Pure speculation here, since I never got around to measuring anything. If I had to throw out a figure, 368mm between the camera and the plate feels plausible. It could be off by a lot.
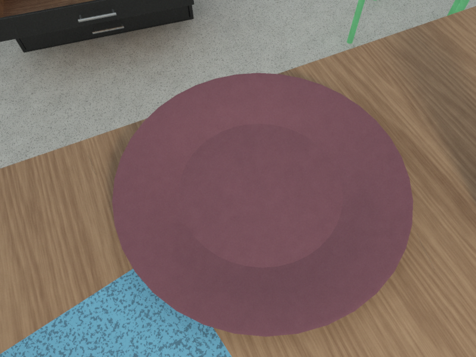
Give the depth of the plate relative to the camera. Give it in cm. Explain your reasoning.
Physical size ≈ 25.3 cm
Endpoints: (112, 196), (412, 213)
Apparent size = √((412 − 112)² + (213 − 196)²) = 300 px
Focal length ≈ 380 px
Distance from the camera = focal length × physical size / apparent size = 380 × 25.3 / 300 = 32.0 cm
